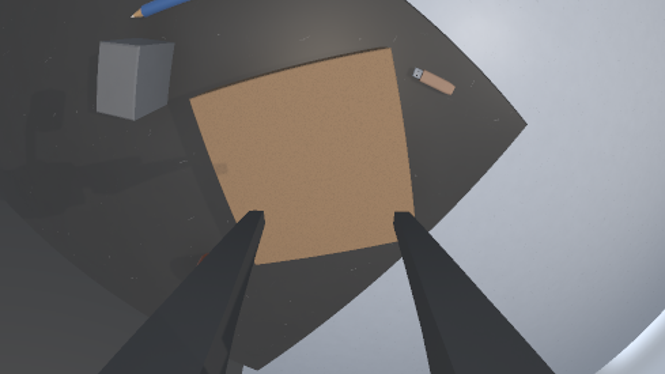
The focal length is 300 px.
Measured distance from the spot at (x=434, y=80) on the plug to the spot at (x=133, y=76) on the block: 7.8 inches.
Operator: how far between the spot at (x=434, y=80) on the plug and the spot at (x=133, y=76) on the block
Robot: 7.8 inches
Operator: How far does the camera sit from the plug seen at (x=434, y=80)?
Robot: 7.6 inches
